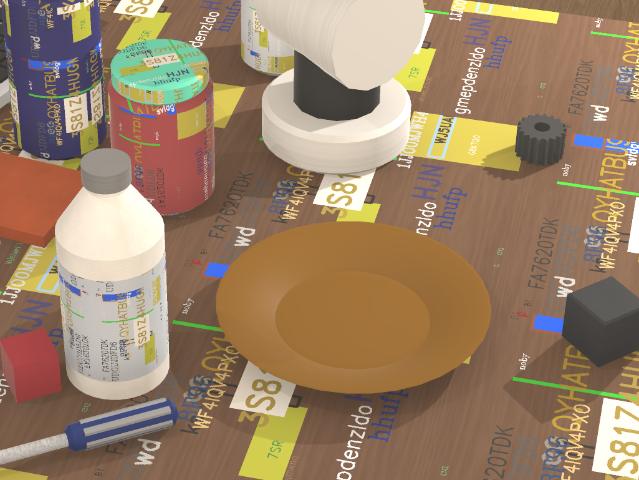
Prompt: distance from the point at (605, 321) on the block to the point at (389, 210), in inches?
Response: A straight line from the point at (605, 321) on the block to the point at (389, 210) would be 8.6in long.

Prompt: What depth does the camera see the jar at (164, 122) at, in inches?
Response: The depth of the jar at (164, 122) is 49.1in.

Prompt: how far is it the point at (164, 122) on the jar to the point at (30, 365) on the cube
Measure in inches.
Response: A string stretched from the point at (164, 122) on the jar to the point at (30, 365) on the cube would measure 8.4in.

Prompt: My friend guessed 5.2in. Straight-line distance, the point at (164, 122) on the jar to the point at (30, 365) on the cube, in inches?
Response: In the real scene, the point at (164, 122) on the jar and the point at (30, 365) on the cube are separated by 8.4in, point to point.

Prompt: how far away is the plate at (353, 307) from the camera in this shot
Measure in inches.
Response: The depth of the plate at (353, 307) is 47.9in.

